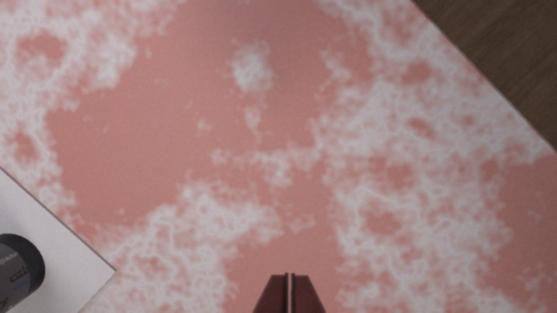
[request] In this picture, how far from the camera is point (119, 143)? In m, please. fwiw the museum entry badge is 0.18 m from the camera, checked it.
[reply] roughly 0.245 m
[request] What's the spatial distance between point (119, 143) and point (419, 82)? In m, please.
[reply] roughly 0.203 m
